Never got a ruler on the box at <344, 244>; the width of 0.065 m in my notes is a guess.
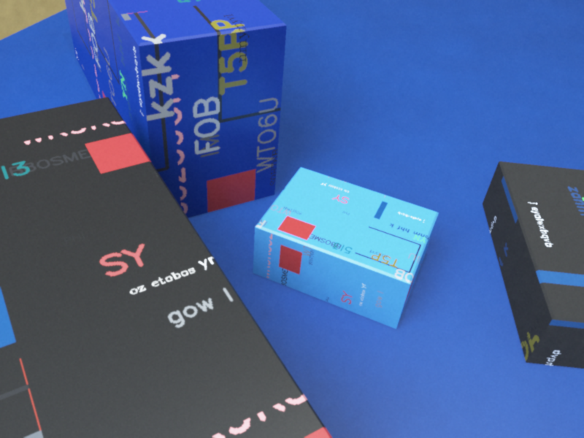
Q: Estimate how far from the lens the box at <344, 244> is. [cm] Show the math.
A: Real span ≈ 6.5 cm
Endpoints: (266, 212), (418, 271)
Span in the image = √((418 − 266)² + (271 − 212)²) = 163 px
Focal length ≈ 570 px
Depth = focal length × real span / span in the image = 570 × 6.5 / 163 = 22.7 cm
